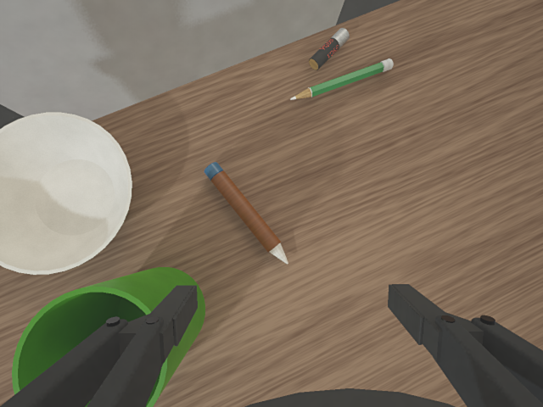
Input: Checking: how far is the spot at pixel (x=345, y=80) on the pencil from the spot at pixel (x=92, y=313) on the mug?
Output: Roughly 31 cm in a straight line.
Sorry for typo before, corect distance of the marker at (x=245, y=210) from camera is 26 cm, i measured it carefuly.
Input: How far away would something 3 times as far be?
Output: That comes to 78 cm.
